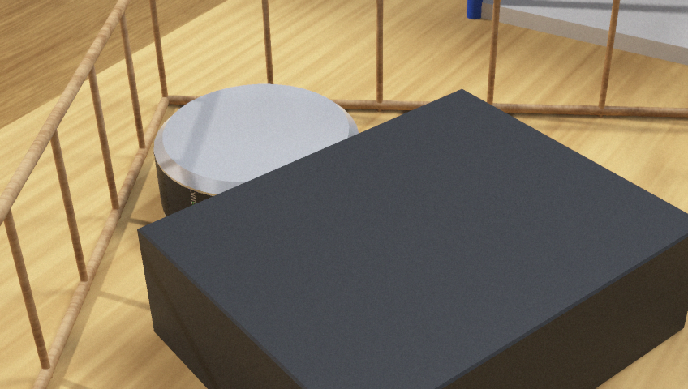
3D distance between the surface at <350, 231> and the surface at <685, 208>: 16.7 centimetres
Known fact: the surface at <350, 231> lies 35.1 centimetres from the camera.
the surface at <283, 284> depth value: 32.9 centimetres
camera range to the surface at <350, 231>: 35.1 centimetres
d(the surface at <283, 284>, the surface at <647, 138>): 22.9 centimetres
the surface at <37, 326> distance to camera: 35 centimetres
